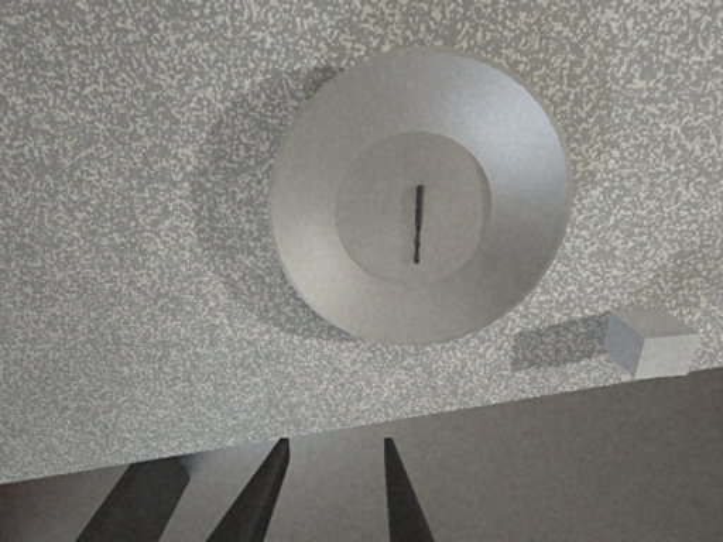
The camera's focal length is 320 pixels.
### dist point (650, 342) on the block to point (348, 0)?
approximately 29.4 cm

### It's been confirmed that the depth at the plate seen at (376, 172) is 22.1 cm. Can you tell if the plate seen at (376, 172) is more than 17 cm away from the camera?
yes

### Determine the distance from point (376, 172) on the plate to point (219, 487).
approximately 174.7 cm

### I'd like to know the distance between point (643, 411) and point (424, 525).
approximately 159.5 cm

